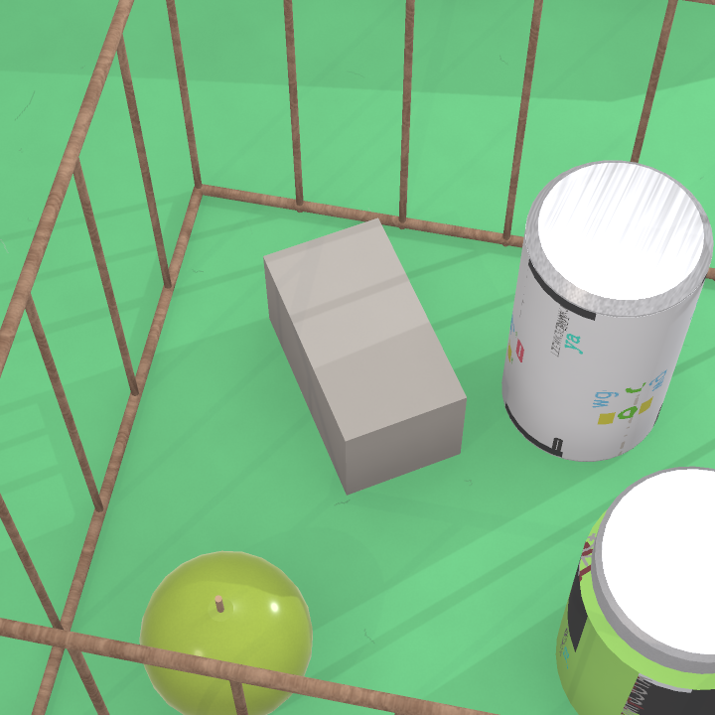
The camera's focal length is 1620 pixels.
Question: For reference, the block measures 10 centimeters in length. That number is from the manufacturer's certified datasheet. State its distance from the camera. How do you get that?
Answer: Physical size = 10.0 cm, as given
Endpoints: (316, 239), (416, 469)
Size in the image = √((416 − 316)² + (469 − 239)²) = 251 px
Distance from the camera = focal length × physical size / size in the image = 1620 × 10.0 / 251 = 64.5 cm
